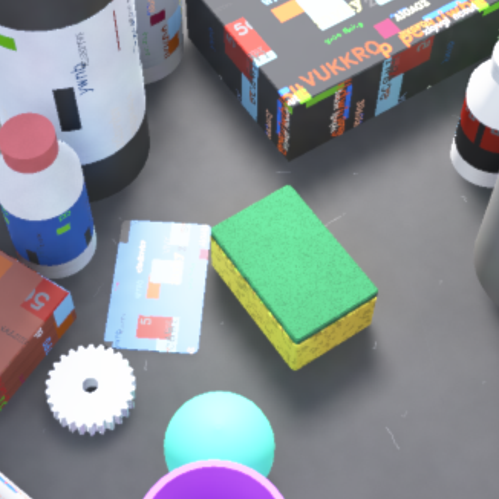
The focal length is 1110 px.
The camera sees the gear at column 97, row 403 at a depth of 60.4cm.
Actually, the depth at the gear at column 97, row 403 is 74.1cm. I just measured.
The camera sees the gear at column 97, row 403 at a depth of 74.1cm.
